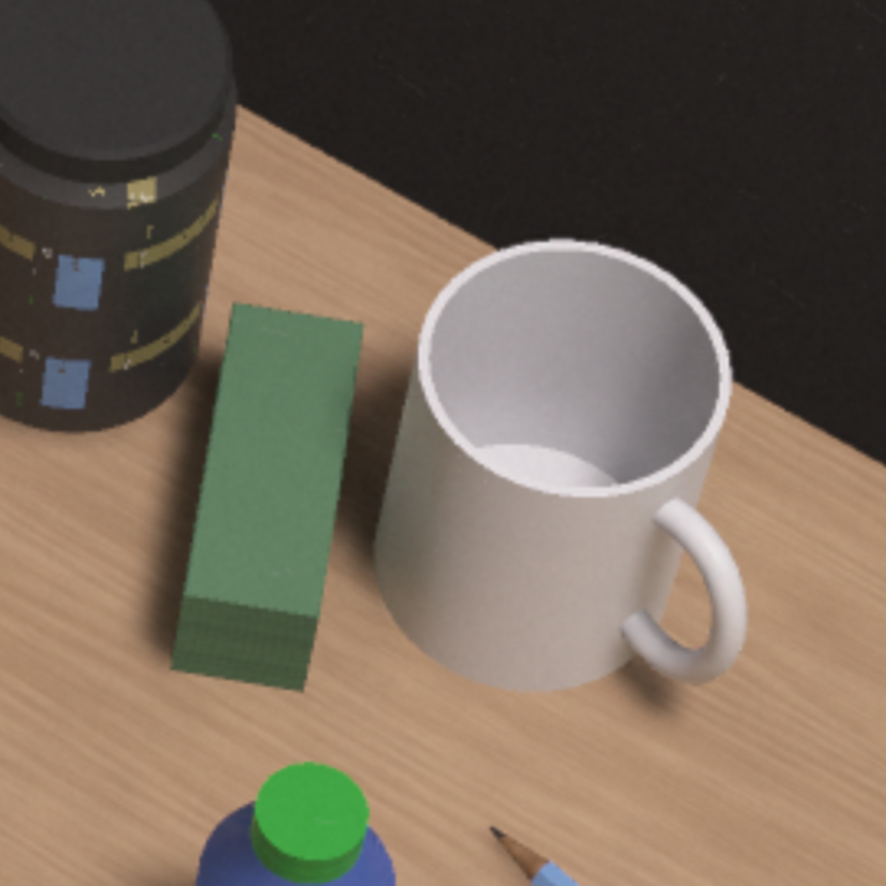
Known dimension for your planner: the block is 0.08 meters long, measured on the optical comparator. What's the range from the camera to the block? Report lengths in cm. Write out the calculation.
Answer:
Actual size: about 8.0 cm (given)
Edge pixels: (238, 681), (299, 316)
Apparent size = sqrt((299 - 238)^2 + (681 - 316)^2) = 370 px
Focal length: about 5610 px
Depth = focal length * actual size / apparent size = 5610 * 8.0 / 370 = 121.3 cm
